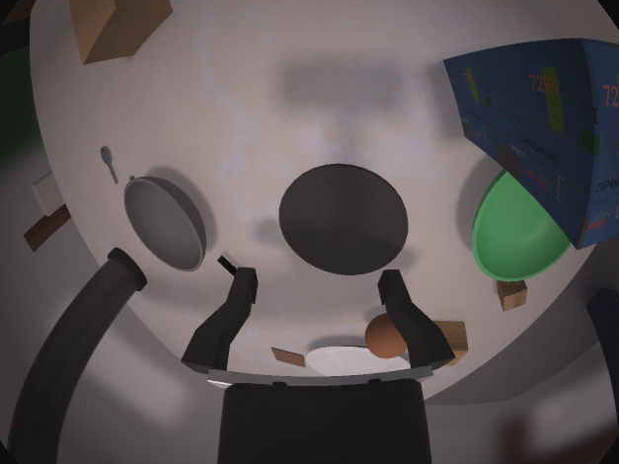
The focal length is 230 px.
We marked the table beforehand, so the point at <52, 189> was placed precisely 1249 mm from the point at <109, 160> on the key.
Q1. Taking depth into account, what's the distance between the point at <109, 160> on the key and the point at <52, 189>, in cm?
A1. 124.9cm

